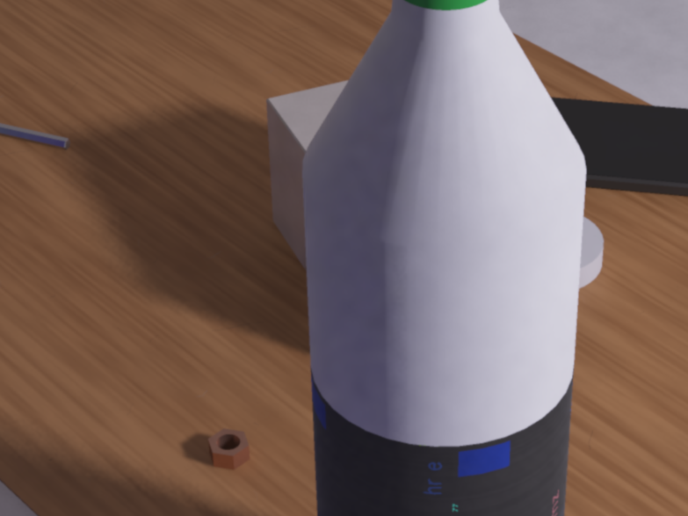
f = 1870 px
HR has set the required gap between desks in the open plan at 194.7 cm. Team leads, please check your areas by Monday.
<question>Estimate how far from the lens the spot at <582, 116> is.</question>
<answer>It's 101.8 cm away.</answer>
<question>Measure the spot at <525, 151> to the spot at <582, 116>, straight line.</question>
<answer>Just about 47.9 cm.</answer>
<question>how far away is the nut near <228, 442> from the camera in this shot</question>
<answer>Maybe 82 cm.</answer>
